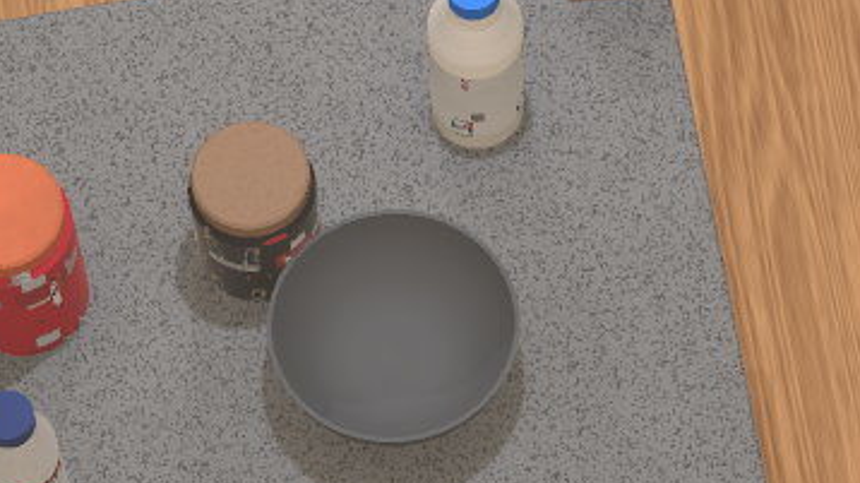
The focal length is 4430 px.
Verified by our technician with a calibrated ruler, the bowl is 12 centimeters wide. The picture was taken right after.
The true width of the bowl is 12 centimeters.
